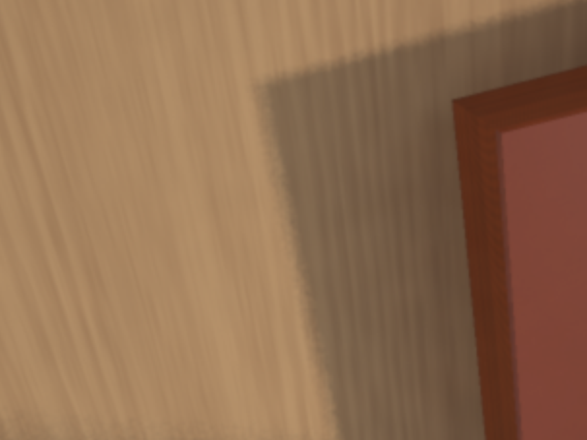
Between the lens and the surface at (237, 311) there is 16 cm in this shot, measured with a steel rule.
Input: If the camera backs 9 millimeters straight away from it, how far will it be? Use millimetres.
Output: 169
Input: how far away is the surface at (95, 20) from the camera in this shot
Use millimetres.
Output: 138
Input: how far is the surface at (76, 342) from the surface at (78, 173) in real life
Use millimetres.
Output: 39
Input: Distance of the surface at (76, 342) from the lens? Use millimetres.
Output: 159
